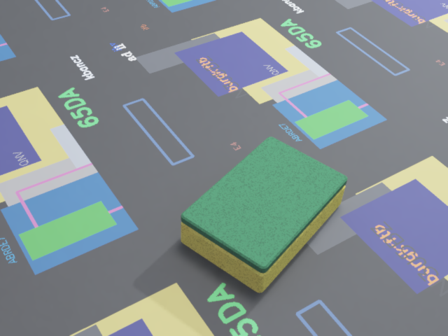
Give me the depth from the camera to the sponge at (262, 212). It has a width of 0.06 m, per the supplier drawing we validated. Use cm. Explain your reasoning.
Physical span = 6.0 cm, as given
Edge pixels: (225, 175), (303, 244)
Span in the image = √((303 - 225)² + (244 - 175)²) = 104 px
Focal length ≈ 620 px
Distance from the camera = focal length · physical span / span in the image = 620 · 6.0 / 104 = 35.8 cm
